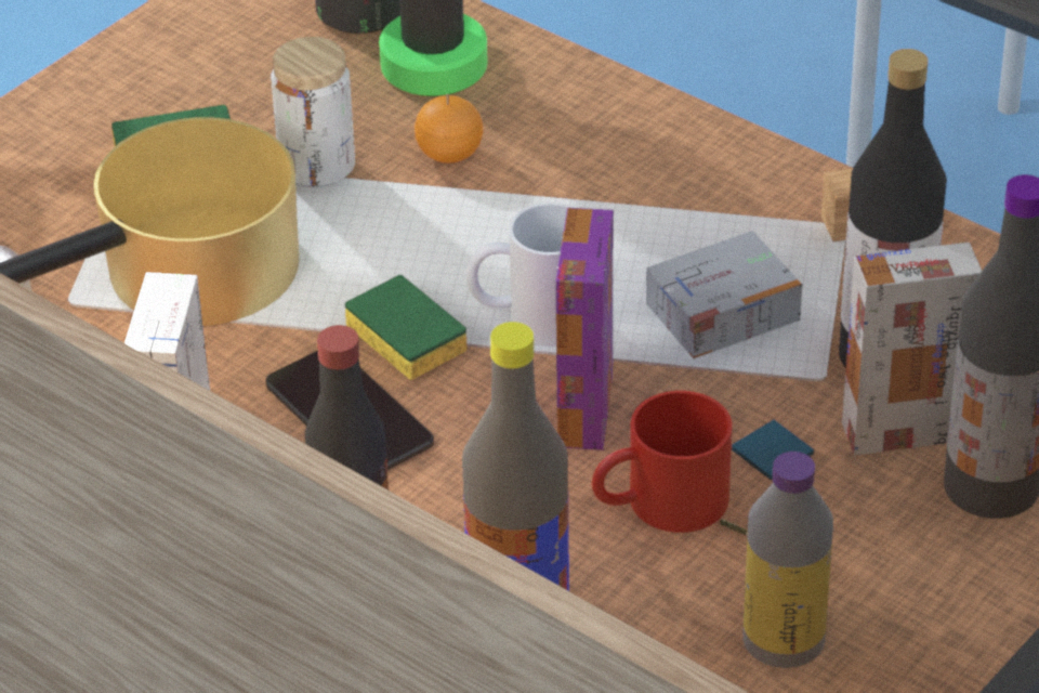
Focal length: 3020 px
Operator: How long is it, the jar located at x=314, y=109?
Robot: approx. 0.13 meters
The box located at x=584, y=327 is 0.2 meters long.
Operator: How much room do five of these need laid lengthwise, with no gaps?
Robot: 1 meter
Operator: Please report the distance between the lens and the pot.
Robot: approx. 2.7 meters
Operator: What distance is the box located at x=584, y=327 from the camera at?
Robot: approx. 2.38 meters
